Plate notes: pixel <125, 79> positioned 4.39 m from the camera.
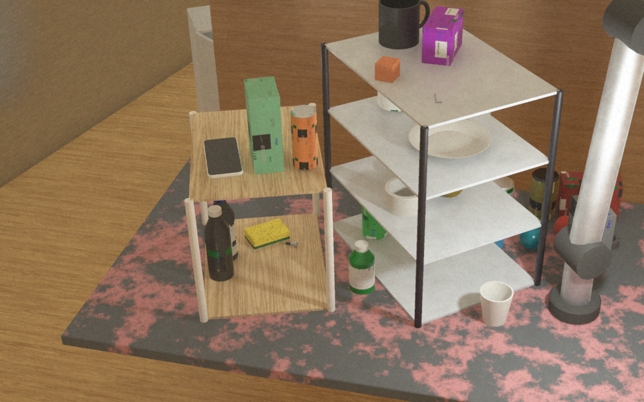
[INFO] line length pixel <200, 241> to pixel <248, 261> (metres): 0.15
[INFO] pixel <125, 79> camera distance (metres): 4.39
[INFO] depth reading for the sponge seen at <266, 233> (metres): 2.2
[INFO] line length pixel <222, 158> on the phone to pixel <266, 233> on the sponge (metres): 0.31
